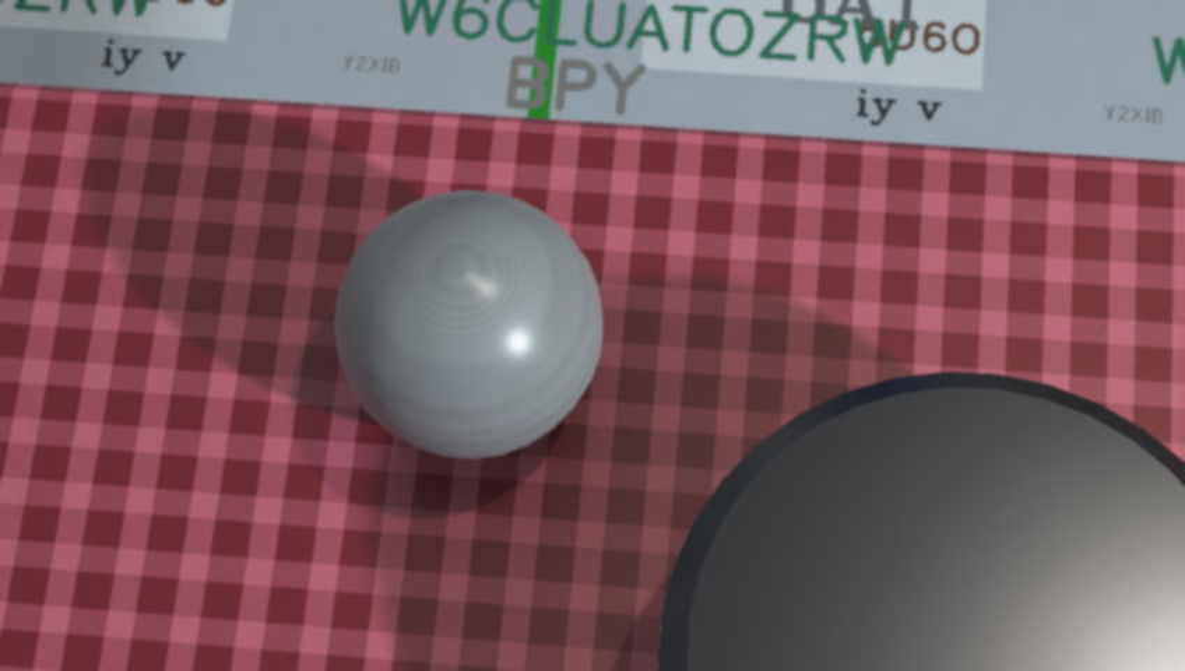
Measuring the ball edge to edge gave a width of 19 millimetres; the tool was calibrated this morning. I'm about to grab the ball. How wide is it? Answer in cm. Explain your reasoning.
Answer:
Actual size ≈ 1.9 cm (as stated)
No estimate is needed, so the answer is 1.9 cm.
